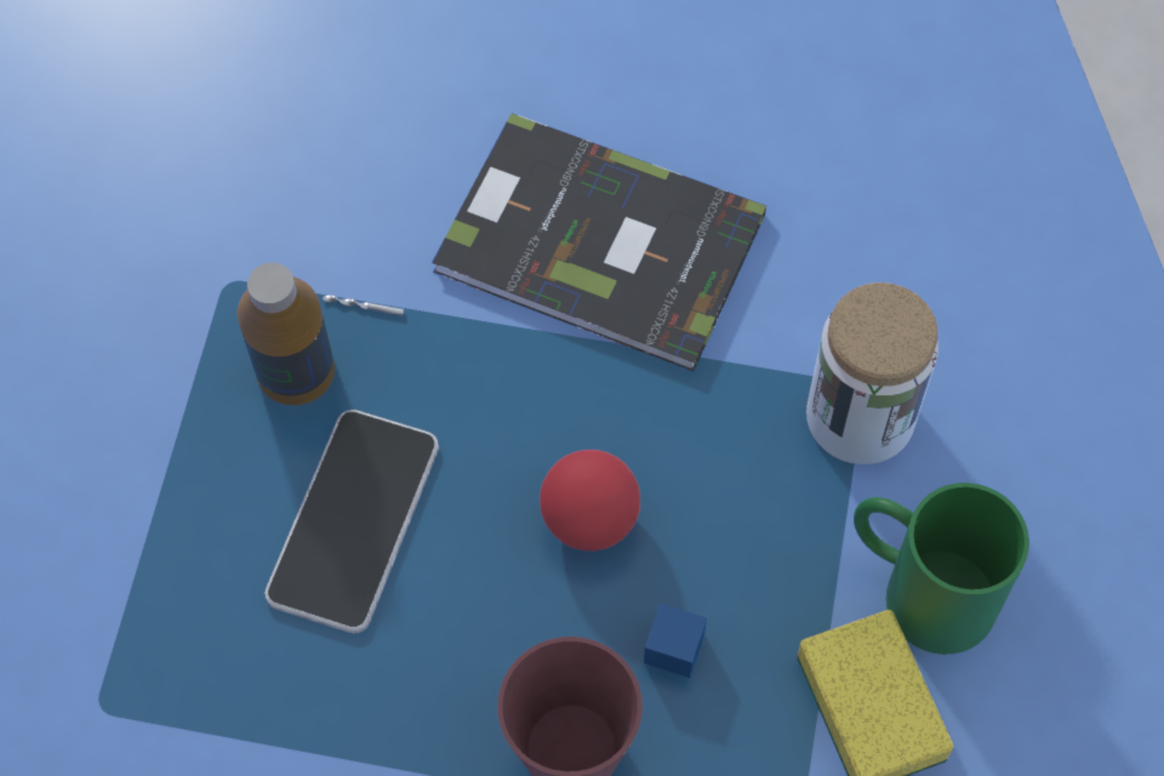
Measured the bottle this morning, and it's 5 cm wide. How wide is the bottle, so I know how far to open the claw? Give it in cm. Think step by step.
Physical size = 5.0 cm (as stated)
No estimate is needed, so the answer is 5.0 cm.
